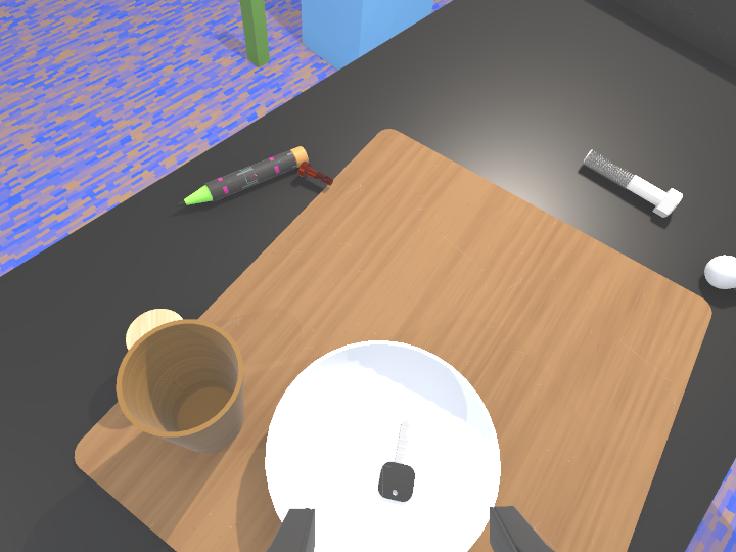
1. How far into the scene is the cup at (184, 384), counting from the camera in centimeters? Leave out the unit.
38.6
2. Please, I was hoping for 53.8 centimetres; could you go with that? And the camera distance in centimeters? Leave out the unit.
38.6
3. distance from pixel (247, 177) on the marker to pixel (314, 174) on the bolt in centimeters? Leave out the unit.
6.4
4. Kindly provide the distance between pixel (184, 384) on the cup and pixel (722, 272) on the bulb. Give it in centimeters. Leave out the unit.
47.5
